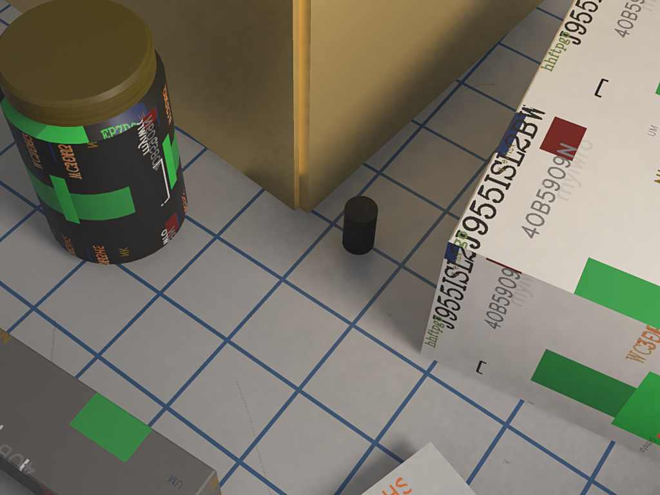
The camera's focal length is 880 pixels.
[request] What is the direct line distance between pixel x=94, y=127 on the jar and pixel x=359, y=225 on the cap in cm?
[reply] 13.4
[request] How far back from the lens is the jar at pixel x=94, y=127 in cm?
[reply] 35.7
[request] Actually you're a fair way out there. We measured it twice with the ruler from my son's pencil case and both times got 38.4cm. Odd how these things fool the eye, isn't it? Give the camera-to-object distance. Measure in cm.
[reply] 38.4
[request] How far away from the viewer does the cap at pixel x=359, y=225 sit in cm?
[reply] 45.6
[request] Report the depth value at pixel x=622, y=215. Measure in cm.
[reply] 37.2
